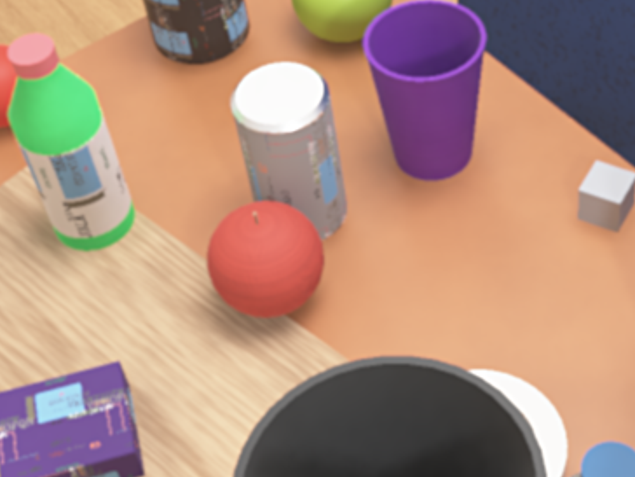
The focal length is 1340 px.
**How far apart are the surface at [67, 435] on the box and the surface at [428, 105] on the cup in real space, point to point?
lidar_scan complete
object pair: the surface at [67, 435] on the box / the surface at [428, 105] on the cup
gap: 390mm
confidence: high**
The vector from the surface at [67, 435] on the box to the surface at [428, 105] on the cup has a length of 390mm.

